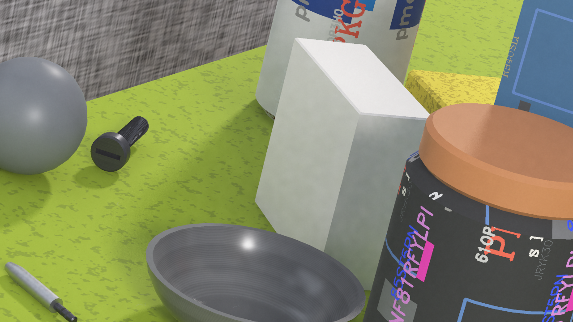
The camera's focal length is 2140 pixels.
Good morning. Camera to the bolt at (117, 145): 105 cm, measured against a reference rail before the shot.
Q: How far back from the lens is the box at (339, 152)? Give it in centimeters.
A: 97.2 cm
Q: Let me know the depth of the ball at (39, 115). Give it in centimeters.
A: 99.8 cm
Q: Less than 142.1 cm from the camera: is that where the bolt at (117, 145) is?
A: yes
